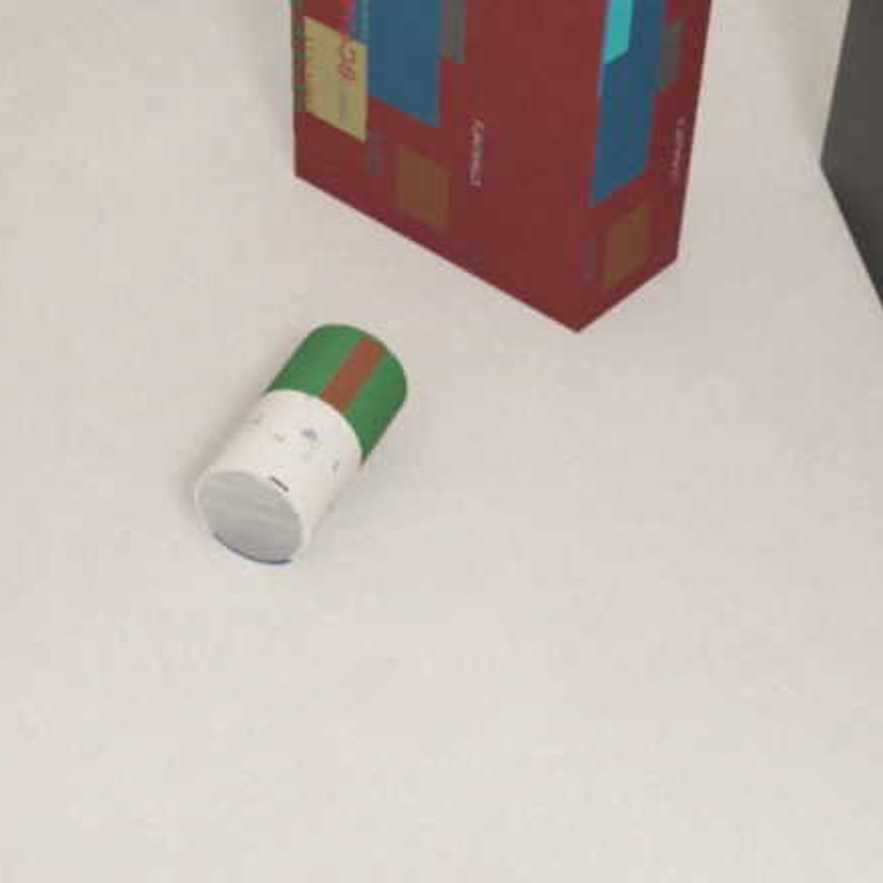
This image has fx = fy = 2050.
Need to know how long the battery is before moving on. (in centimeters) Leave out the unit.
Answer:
5.6
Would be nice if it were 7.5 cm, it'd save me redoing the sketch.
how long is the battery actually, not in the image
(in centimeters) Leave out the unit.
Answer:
5.6
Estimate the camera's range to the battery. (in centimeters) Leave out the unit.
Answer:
41.4
